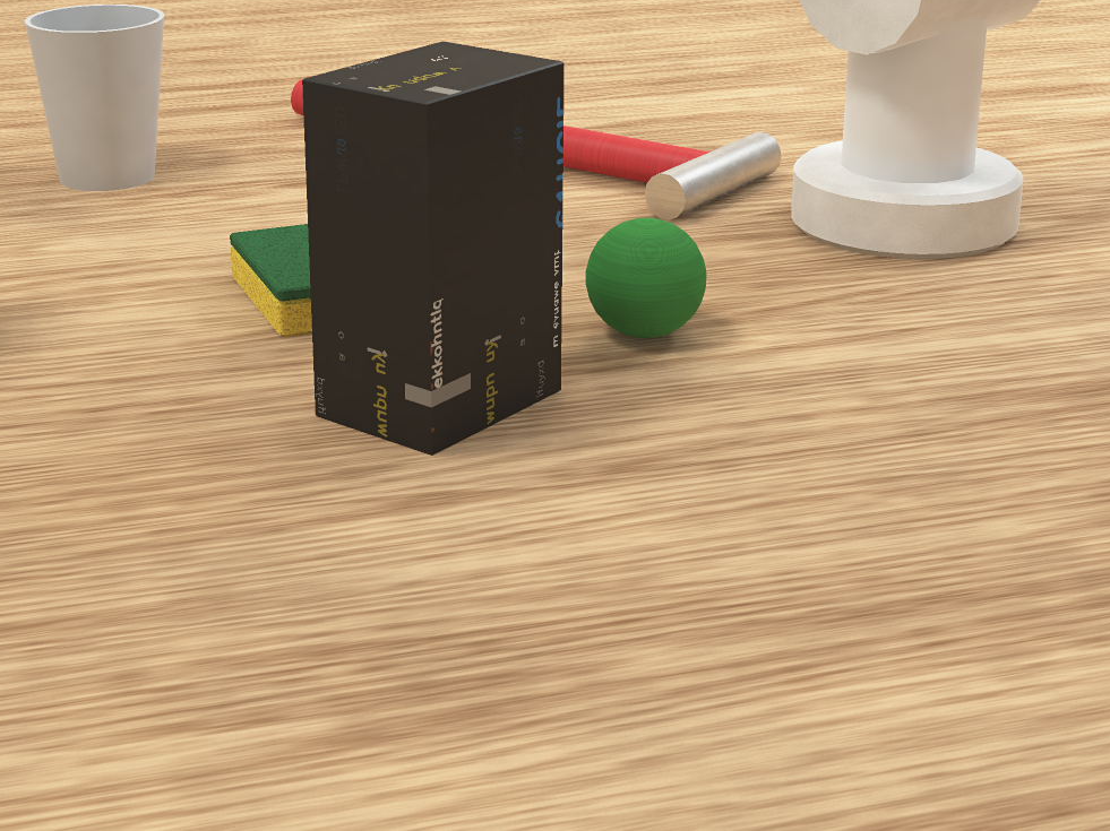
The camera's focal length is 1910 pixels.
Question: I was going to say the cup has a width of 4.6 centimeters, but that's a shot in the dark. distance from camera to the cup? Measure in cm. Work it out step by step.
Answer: Physical span ≈ 6.8 cm
Edge pixels: (42, 97), (158, 97)
Apparent span = 158 - 42 = 116 px
Distance = focal length · physical span / apparent span = 1910 · 6.8 / 116 = 112.0 cm
